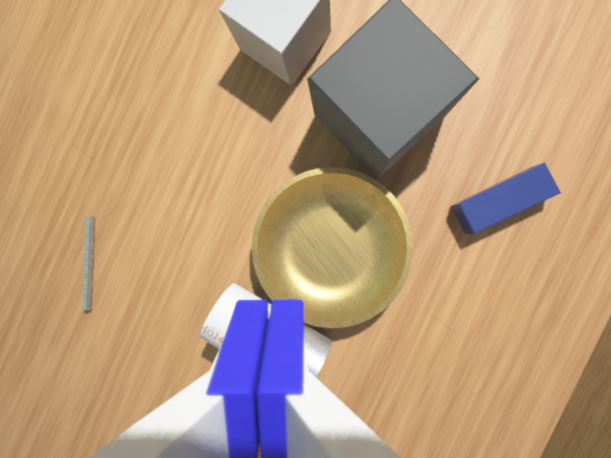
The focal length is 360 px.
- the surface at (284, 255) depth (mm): 202
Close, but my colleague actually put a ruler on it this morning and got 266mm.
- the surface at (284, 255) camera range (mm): 266
